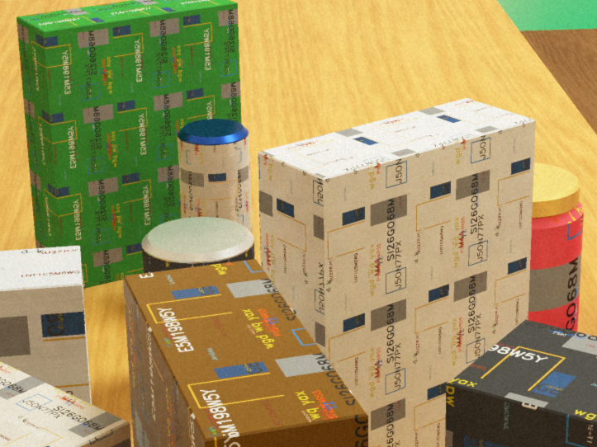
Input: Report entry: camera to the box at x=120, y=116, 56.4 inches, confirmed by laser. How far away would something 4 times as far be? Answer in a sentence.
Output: It works out to 225.6 inches.
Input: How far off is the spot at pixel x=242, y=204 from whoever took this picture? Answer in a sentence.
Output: That's 55.2 inches.
